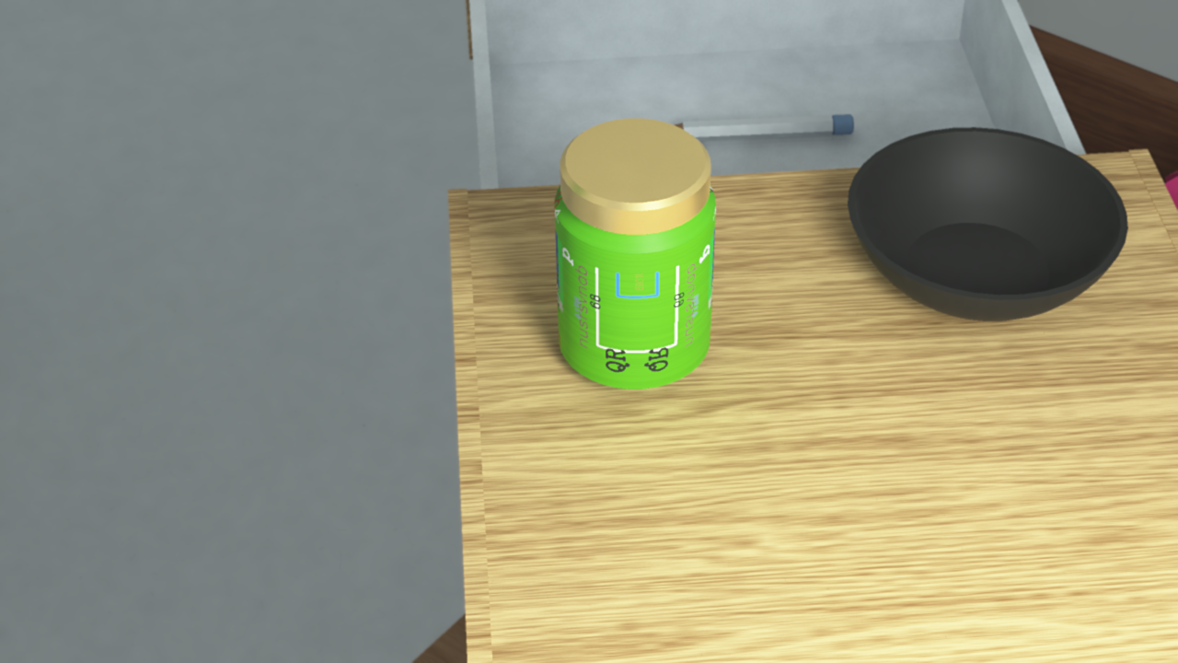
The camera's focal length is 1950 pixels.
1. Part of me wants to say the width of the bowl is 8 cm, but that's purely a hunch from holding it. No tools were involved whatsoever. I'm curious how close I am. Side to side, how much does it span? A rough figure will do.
about 11 cm
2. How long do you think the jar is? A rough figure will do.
about 10 cm
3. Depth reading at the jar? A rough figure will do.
about 71 cm
